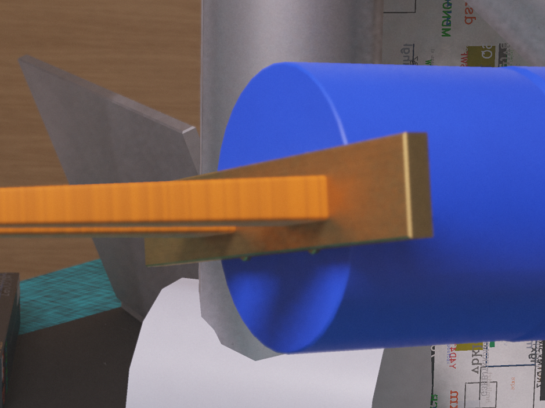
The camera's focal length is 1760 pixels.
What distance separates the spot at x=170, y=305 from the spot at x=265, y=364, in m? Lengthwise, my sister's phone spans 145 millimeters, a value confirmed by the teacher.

about 0.05 meters

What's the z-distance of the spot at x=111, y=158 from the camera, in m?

about 1.071 meters

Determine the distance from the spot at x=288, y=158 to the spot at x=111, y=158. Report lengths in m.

about 0.682 meters

